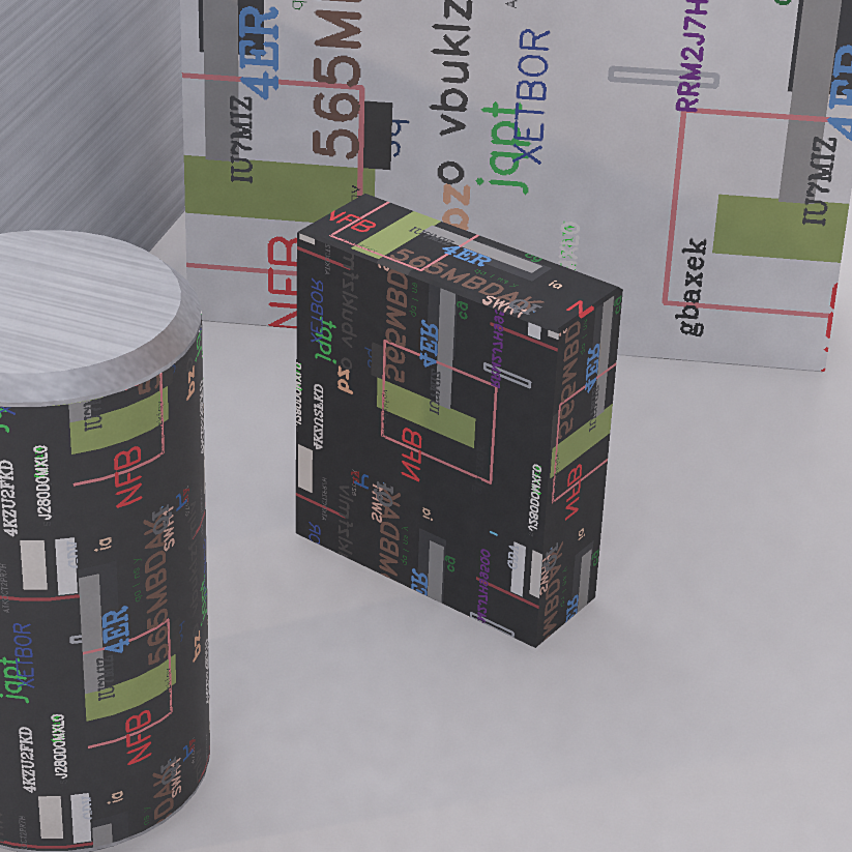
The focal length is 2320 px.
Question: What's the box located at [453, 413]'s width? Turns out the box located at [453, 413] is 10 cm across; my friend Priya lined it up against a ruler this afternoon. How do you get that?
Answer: Physical span = 10.0 cm, as given
There's nothing to calculate: the width is 10.0 cm.
